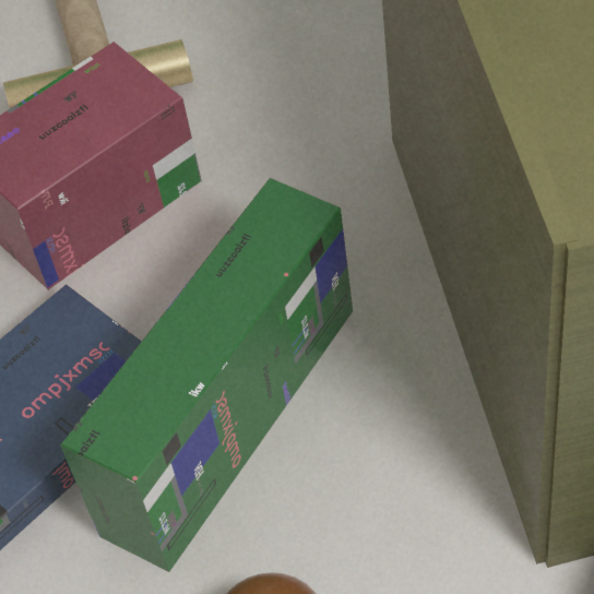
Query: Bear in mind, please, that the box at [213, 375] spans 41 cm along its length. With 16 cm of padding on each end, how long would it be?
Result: 73 cm.
